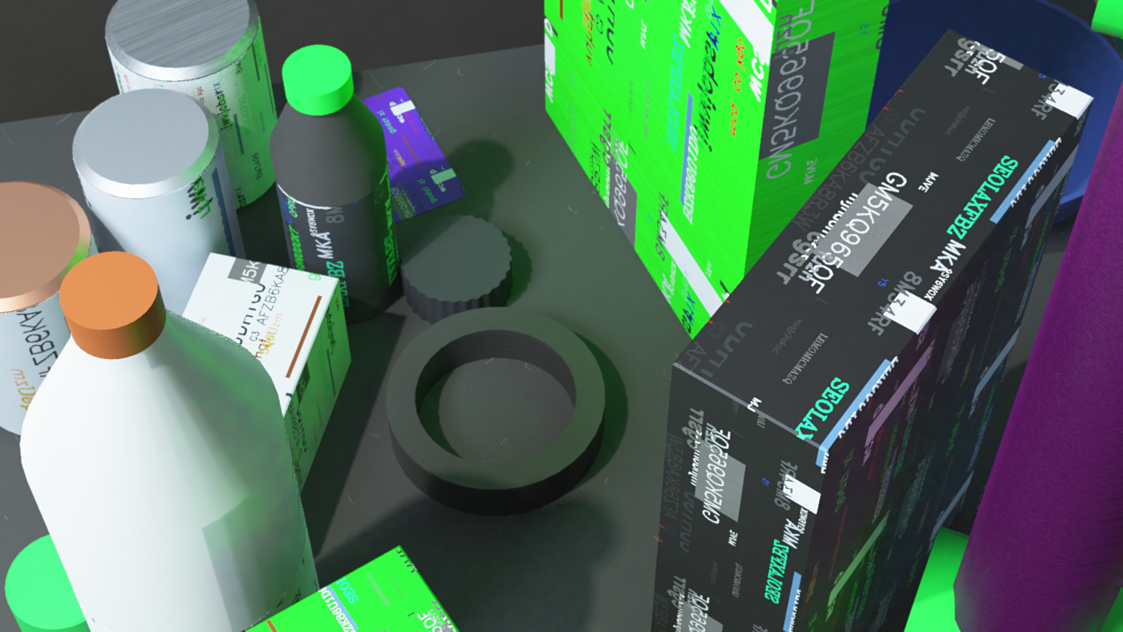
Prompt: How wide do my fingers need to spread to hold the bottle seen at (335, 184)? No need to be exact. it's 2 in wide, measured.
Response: 2 in

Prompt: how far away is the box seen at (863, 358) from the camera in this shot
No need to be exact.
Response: 24 in

